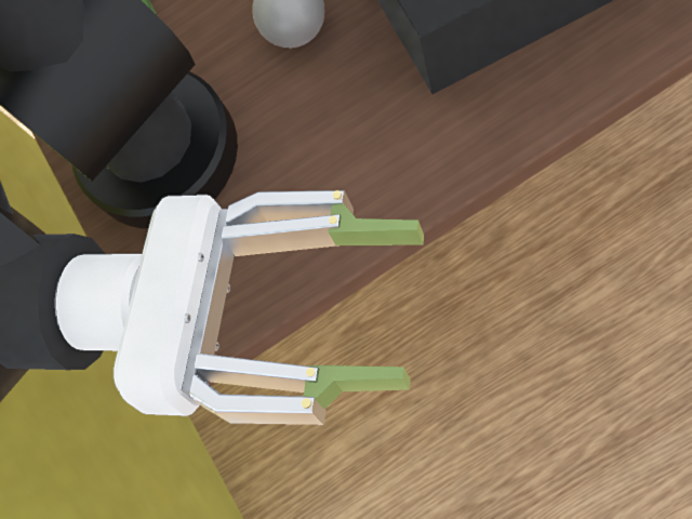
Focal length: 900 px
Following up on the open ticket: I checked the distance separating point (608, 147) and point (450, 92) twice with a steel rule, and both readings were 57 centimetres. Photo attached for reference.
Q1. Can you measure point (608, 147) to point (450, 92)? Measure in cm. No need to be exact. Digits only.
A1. 57

